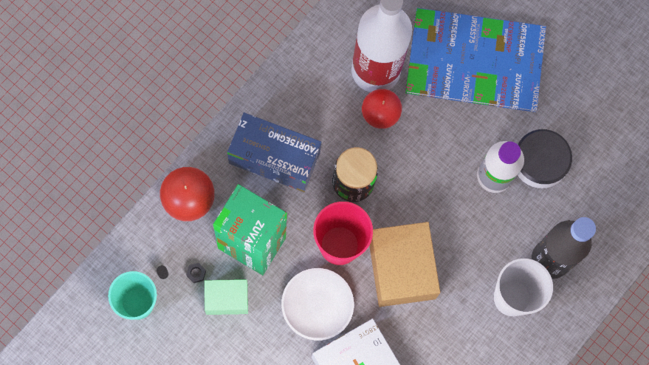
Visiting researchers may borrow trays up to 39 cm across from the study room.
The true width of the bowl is 10 cm.
